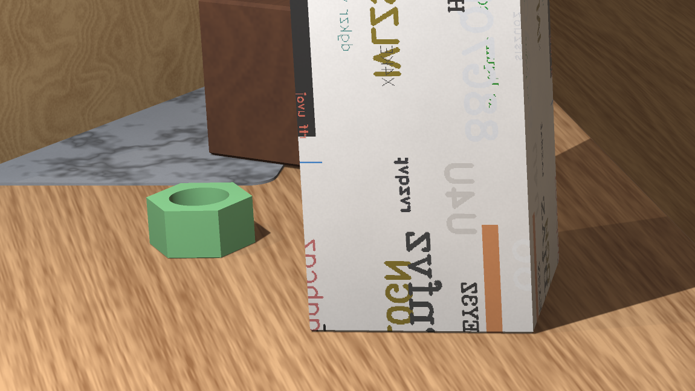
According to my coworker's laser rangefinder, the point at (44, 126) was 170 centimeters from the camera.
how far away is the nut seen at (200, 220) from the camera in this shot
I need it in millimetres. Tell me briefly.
1512 millimetres from the camera.
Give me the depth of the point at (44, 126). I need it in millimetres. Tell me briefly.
That's 1700 millimetres.
